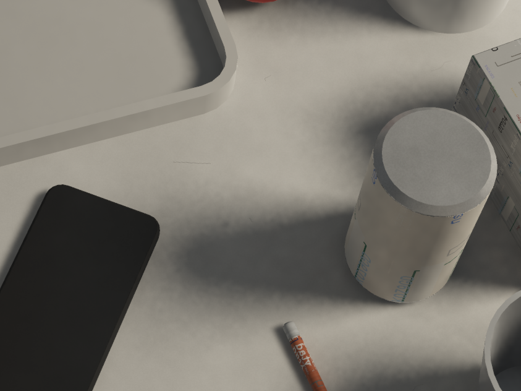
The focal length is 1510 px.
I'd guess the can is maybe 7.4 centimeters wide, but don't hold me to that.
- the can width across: 6.4 centimeters.
